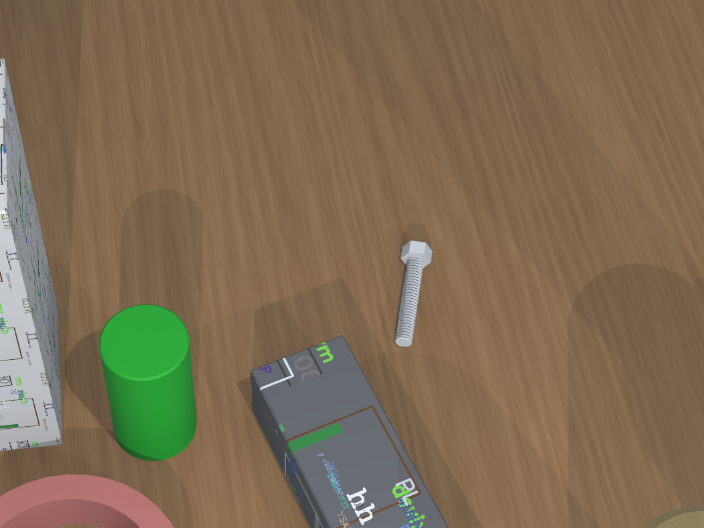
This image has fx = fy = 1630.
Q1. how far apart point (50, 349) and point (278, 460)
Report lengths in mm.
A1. 110 millimetres

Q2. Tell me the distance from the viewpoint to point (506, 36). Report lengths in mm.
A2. 865 millimetres

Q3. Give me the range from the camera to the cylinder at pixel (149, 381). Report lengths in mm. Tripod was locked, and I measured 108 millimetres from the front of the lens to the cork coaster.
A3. 659 millimetres

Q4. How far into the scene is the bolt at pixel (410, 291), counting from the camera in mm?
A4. 760 millimetres

